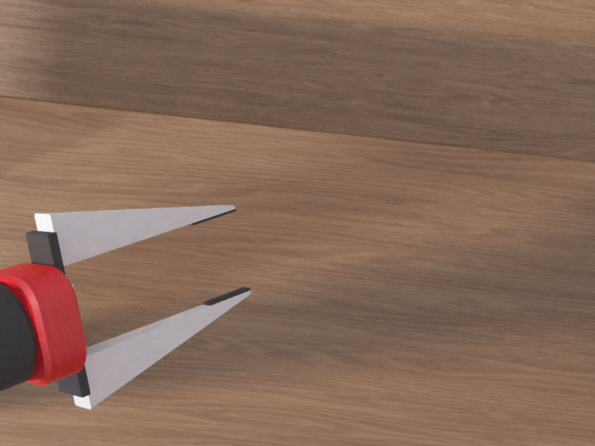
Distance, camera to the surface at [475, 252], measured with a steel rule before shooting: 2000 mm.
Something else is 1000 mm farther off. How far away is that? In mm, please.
3000
